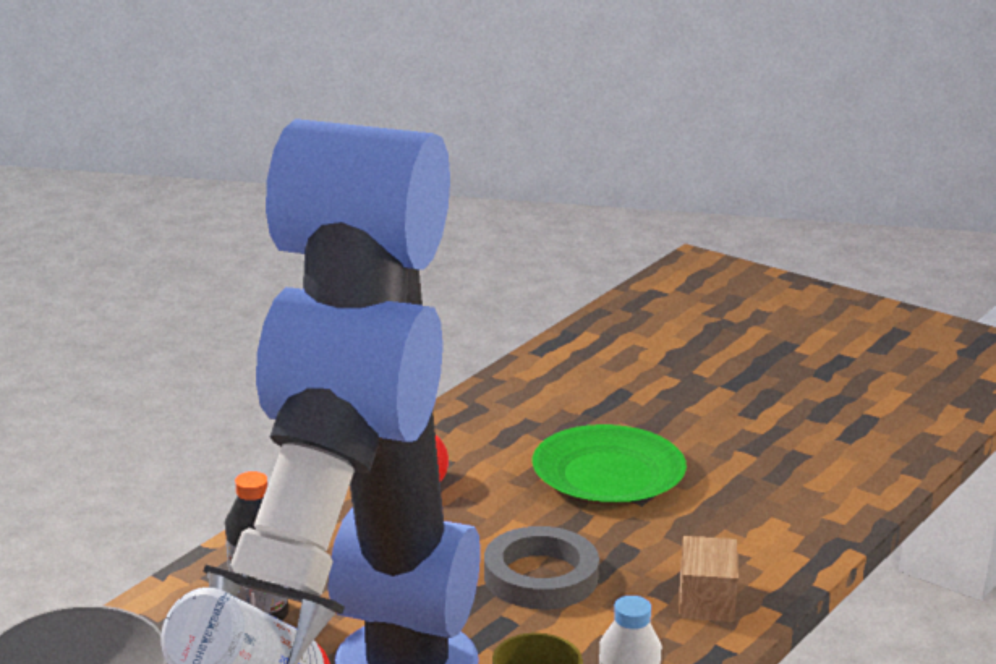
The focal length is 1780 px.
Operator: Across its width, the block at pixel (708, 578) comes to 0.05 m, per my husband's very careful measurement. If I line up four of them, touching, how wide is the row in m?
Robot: 0.2 m
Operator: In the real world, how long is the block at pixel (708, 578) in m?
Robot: 0.08 m
